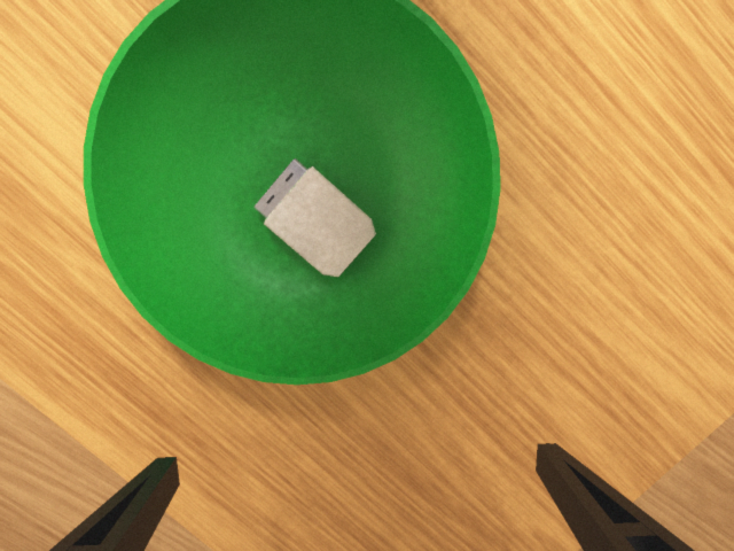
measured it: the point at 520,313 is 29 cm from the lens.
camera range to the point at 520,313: 29 cm
